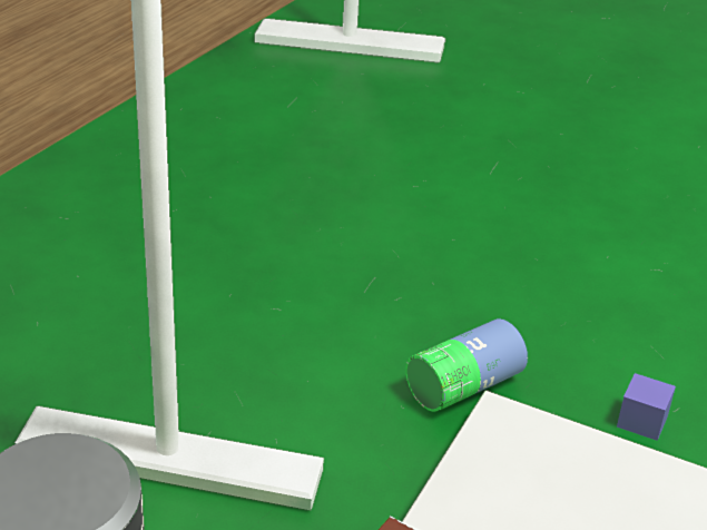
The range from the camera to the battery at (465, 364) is 68.2 cm.
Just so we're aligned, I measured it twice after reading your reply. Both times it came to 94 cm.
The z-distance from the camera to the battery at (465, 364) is 94 cm.
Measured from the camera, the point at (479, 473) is 86.1 cm away.
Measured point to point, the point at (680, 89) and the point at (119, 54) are 220.4 cm apart.
